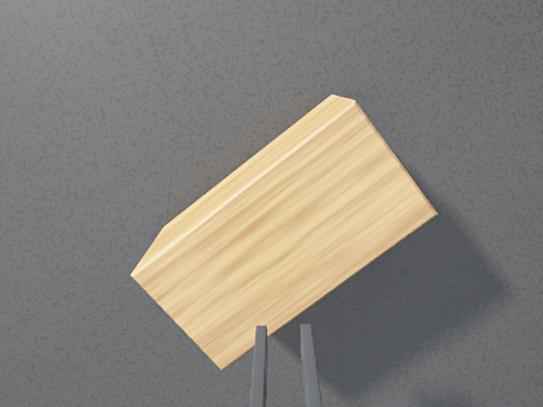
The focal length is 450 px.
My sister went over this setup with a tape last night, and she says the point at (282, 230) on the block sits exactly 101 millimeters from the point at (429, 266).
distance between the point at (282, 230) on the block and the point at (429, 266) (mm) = 101
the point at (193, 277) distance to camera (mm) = 161
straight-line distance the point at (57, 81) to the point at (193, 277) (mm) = 108
